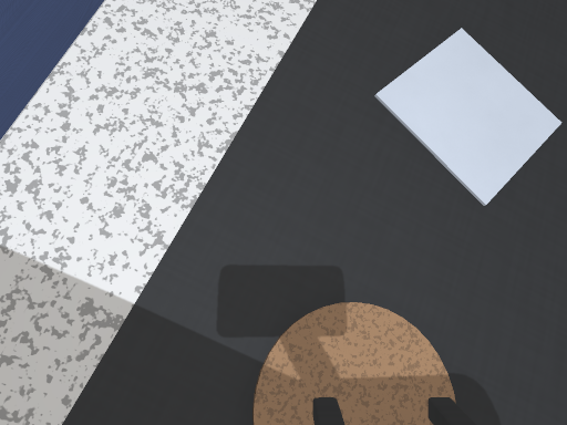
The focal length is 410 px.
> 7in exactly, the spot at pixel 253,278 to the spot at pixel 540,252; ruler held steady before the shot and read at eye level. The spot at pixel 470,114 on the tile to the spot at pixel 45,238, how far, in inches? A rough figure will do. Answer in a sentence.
As the crow flies, the spot at pixel 470,114 on the tile to the spot at pixel 45,238 is 10in.
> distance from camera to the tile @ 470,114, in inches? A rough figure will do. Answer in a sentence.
The tile @ 470,114 is at a depth of 11in.
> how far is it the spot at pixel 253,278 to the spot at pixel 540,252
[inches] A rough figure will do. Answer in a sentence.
The distance from the spot at pixel 253,278 to the spot at pixel 540,252 is 7in.
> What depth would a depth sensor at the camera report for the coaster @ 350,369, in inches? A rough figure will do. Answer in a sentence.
The z-distance from the camera to the coaster @ 350,369 is 8in.
